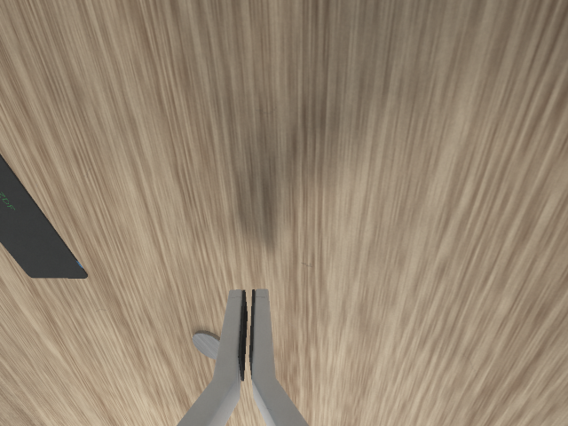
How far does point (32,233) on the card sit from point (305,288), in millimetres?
144 mm
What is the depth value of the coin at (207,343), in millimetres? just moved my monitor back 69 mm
177 mm
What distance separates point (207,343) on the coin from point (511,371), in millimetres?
128 mm
